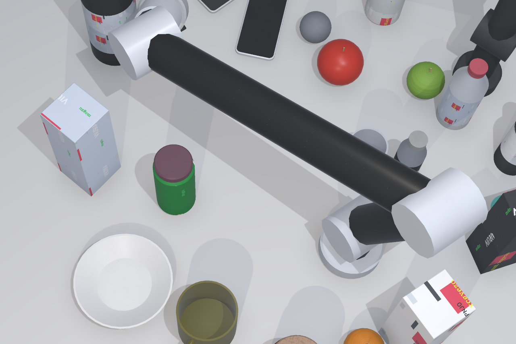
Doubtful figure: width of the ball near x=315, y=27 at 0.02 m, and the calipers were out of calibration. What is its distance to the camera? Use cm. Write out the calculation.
True size: about 5.5 cm
Edge pixels: (299, 27), (331, 27)
Size in the image = 331 - 299 = 32 px
Focal length: about 900 px
Depth = focal length * true size / size in the image = 900 * 5.5 / 32 = 154.7 cm
